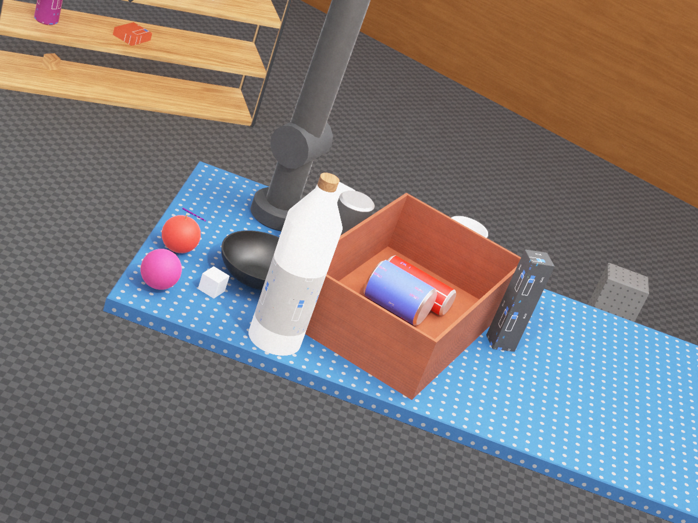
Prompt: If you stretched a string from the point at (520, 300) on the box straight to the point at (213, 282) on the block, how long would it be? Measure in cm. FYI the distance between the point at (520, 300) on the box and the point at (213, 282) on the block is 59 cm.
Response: 59 cm

